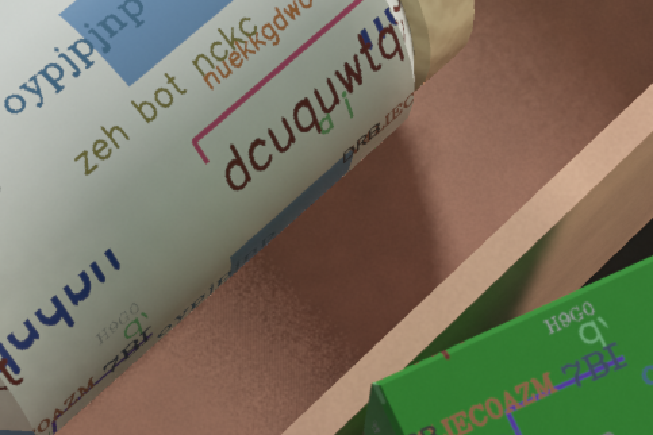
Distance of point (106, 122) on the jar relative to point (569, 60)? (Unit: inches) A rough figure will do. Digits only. 7
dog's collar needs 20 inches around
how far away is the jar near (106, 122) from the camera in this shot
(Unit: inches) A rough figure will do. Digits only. 11
